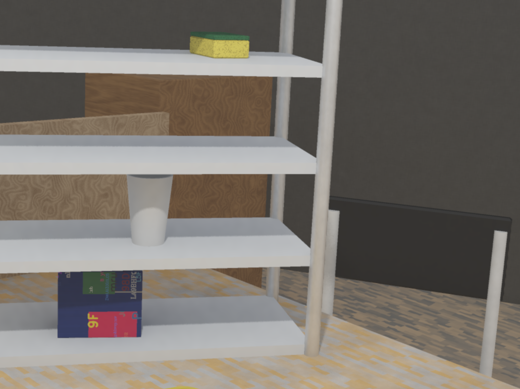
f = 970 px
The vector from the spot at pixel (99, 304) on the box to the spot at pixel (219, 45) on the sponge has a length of 0.4 m.
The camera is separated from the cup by 1.36 m.
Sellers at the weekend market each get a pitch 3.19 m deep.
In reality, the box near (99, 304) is 0.12 m wide.
